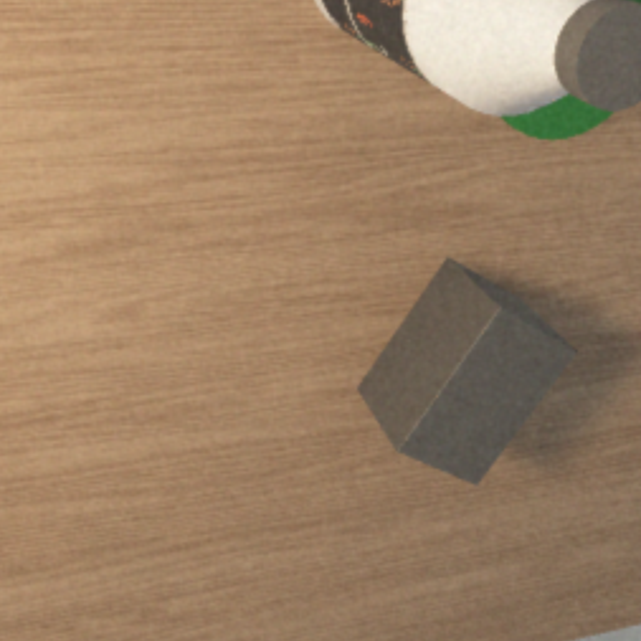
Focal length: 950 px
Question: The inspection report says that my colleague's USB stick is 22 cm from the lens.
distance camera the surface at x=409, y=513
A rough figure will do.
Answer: 61 cm.

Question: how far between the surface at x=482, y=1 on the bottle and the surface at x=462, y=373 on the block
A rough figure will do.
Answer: 23 cm.

